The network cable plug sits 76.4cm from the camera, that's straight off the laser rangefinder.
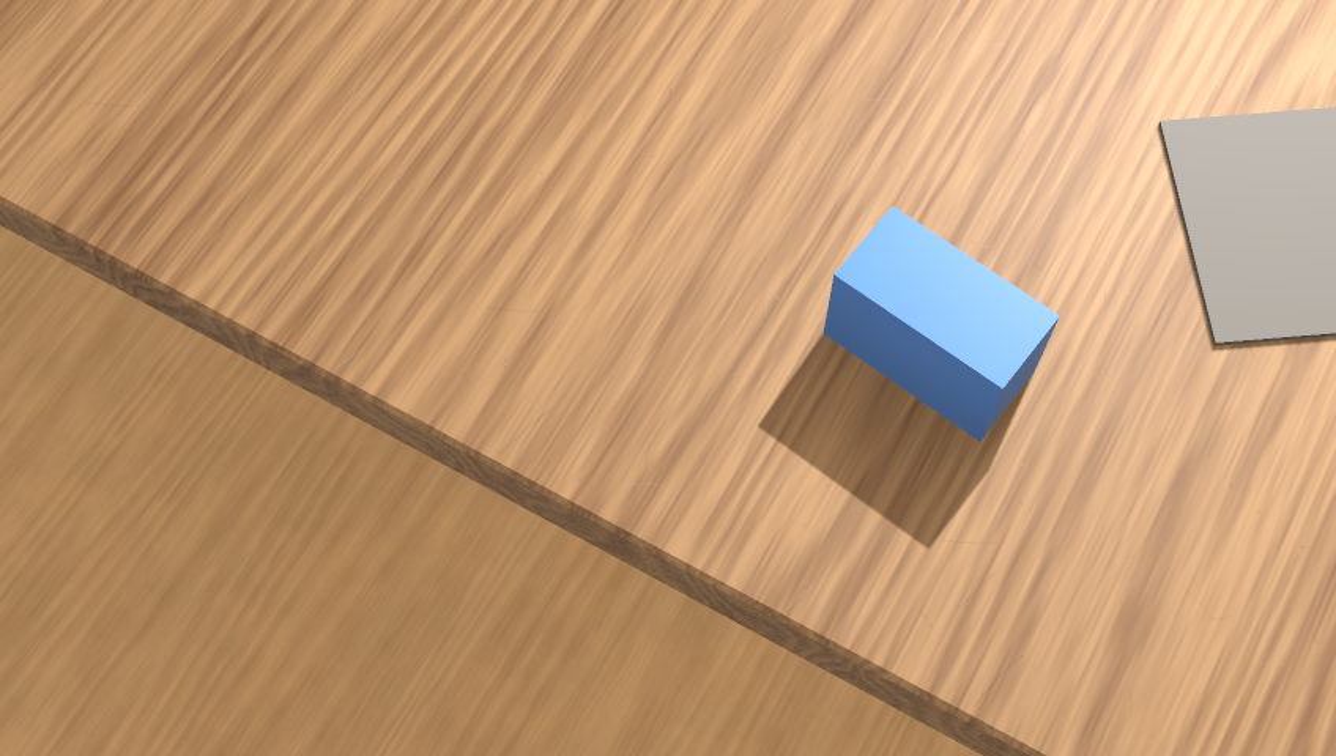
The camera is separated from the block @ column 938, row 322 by 53cm.
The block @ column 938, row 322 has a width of 6.8cm.
